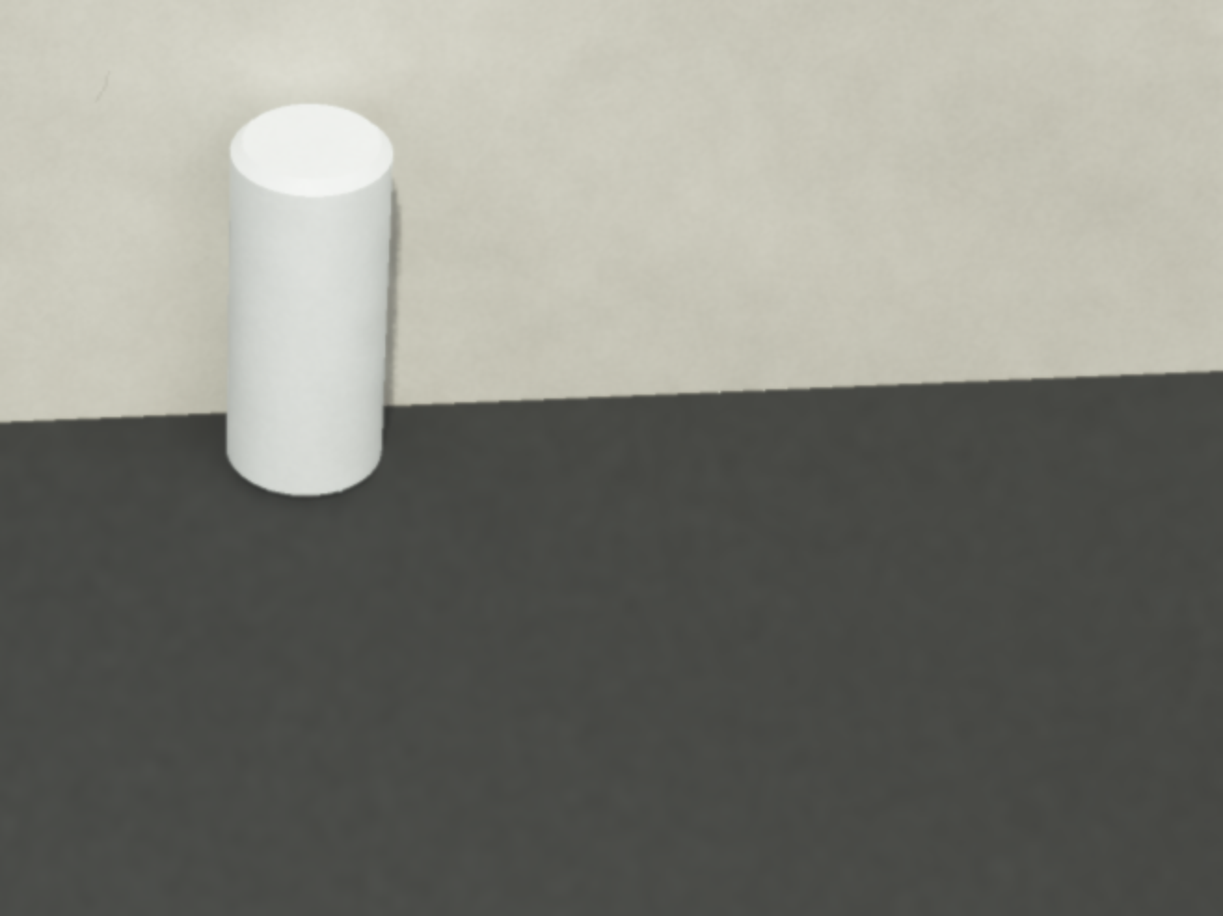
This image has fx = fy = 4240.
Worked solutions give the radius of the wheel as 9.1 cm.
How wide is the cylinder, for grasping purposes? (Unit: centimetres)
1.8 cm
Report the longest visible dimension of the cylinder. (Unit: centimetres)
4.6 cm
